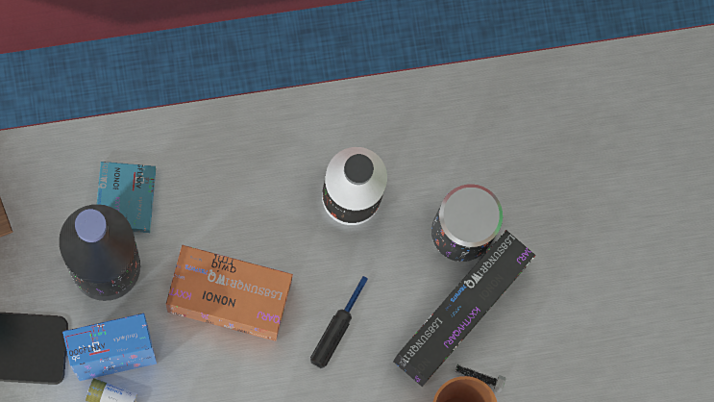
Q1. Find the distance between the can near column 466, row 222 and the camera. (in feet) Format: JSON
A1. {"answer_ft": 9}

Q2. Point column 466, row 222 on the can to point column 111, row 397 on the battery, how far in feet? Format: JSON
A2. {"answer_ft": 1.4}

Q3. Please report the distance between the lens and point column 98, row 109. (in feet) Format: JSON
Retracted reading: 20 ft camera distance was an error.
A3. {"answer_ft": 11.8}

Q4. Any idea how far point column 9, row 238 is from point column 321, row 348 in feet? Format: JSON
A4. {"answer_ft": 1.2}

